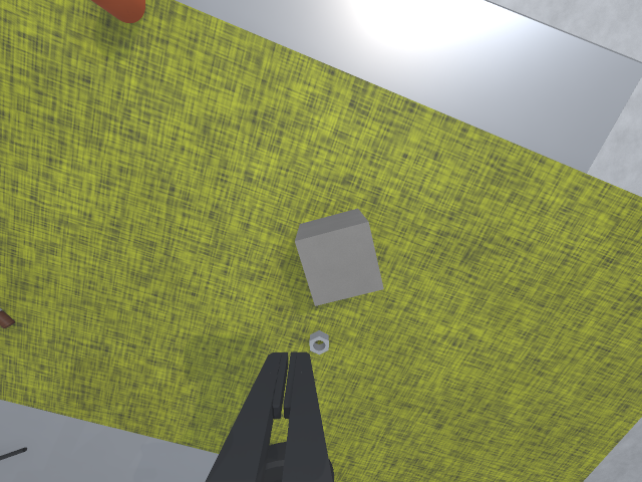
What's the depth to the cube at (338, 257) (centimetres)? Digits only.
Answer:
16.6
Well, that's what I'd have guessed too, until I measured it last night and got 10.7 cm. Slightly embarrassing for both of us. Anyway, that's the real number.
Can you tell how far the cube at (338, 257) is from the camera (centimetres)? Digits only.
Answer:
10.7
